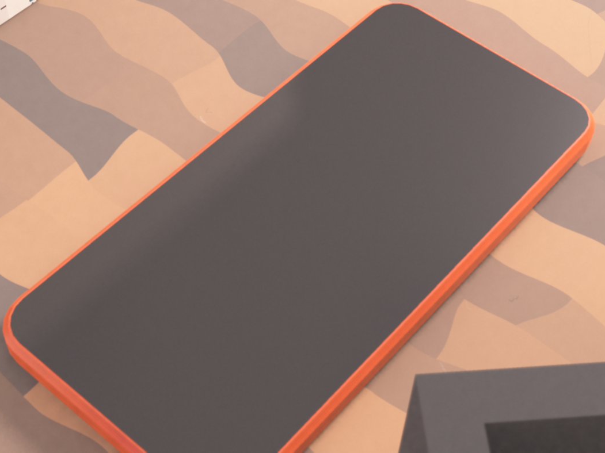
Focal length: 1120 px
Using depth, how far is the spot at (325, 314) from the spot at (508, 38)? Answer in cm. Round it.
The distance is about 12 cm.
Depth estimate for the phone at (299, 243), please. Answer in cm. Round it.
The phone at (299, 243) sits about 27 cm away.
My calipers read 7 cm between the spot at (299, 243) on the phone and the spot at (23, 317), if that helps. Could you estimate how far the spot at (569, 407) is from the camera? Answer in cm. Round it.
The depth is 18 cm.
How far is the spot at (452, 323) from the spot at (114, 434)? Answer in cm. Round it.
Straight line: 9 cm.
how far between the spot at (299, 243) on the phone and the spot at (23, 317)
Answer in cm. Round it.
You said it's 7 cm.
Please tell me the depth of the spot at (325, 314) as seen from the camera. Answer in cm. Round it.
27 cm from the camera.
